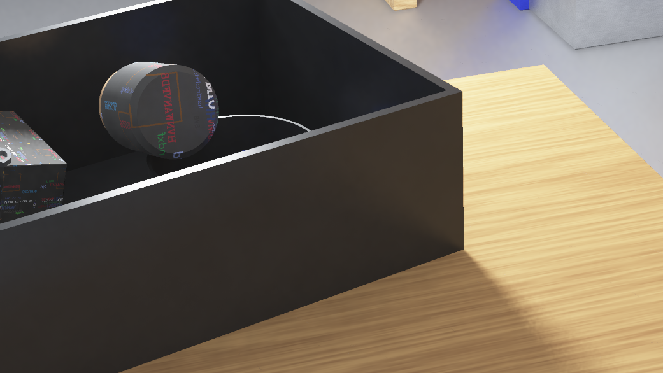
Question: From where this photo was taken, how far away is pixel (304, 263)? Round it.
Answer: 1.4 metres

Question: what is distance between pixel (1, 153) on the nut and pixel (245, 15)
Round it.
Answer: 0.4 metres

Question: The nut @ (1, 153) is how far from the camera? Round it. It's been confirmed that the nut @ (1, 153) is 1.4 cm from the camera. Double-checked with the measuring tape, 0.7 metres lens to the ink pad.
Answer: Roughly 1.4 metres. The 1.4 cm figure must have the wrong number or unit.

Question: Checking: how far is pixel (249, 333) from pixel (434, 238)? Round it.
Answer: 0.2 metres

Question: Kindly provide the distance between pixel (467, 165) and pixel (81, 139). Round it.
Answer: 0.4 metres

